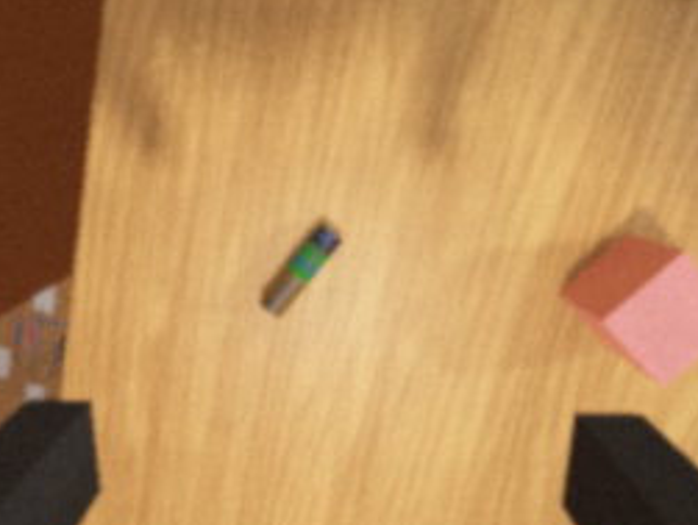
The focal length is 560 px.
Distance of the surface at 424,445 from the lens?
about 31 cm
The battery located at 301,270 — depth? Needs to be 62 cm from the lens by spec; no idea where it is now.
about 26.9 cm
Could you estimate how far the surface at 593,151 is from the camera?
about 28.2 cm
